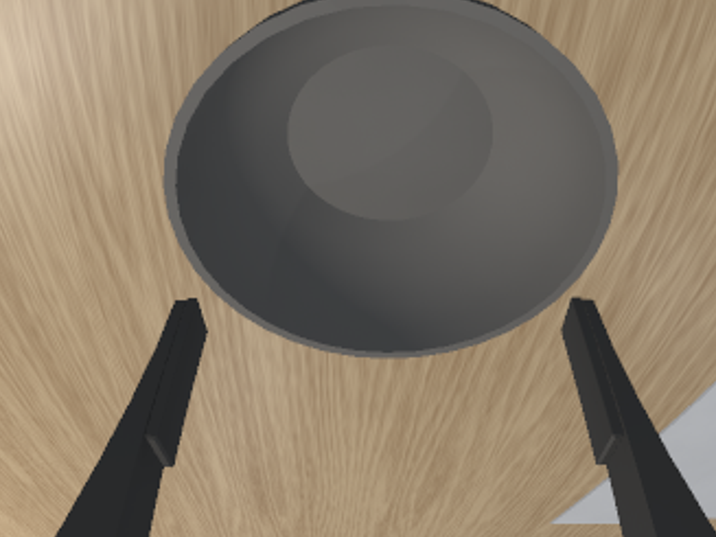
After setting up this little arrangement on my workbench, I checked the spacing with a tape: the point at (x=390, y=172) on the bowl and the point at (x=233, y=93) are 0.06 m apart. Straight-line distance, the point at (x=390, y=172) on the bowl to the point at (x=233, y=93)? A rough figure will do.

0.06 m

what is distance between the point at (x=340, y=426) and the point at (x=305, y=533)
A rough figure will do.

0.19 m

